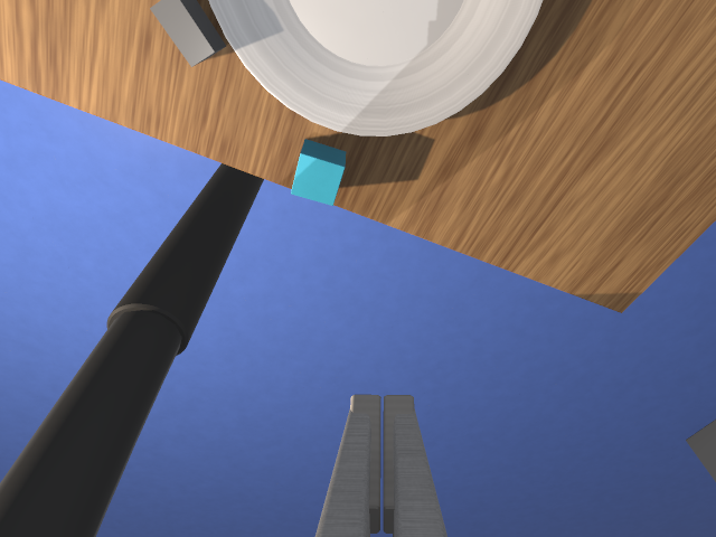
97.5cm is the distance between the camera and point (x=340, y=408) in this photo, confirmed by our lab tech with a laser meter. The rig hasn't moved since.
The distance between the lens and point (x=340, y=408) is 97.5cm.
